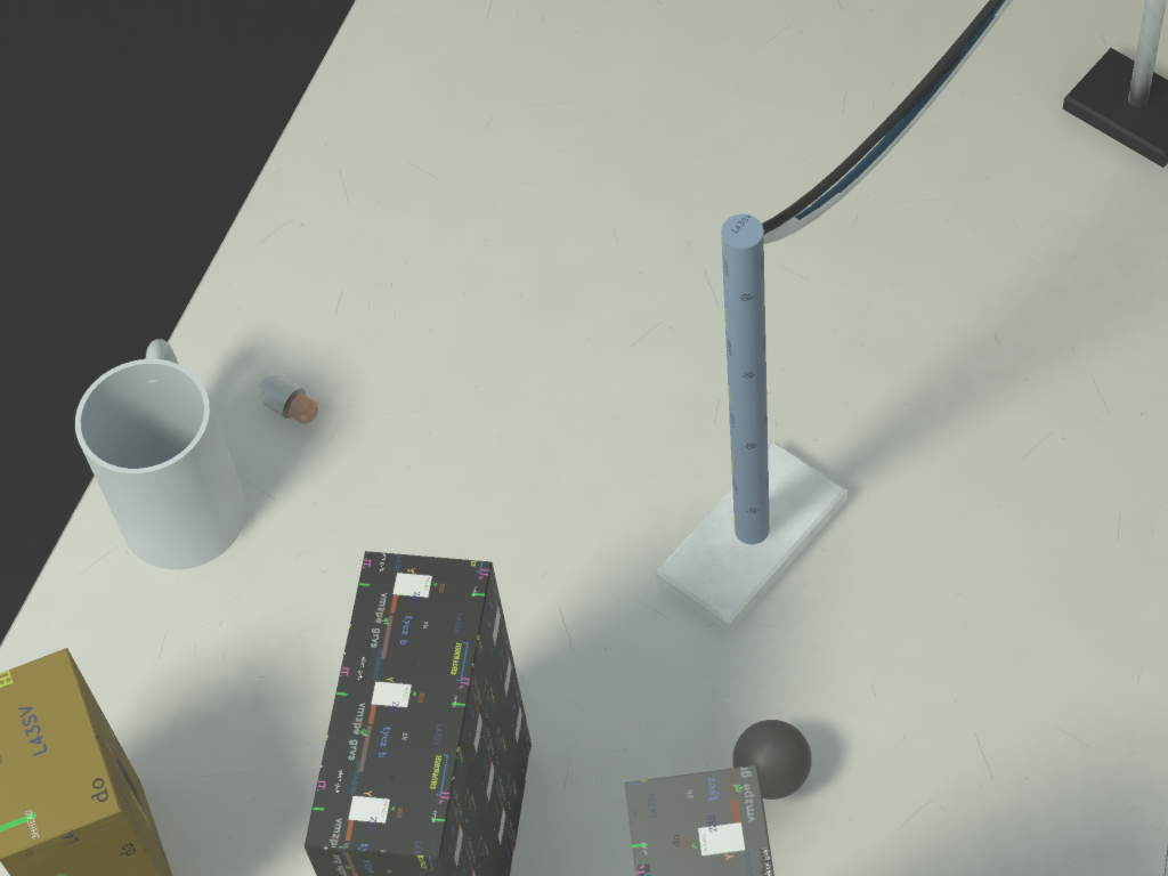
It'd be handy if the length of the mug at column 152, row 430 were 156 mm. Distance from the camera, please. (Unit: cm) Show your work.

True size ≈ 12.6 cm
Endpoints: (119, 366), (209, 560)
Apparent size = √((209 - 119)² + (560 - 366)²) = 214 px
Focal length ≈ 2560 px
Distance from the camera = focal length · true size / apparent size = 2560 · 12.6 / 214 = 150.7 cm
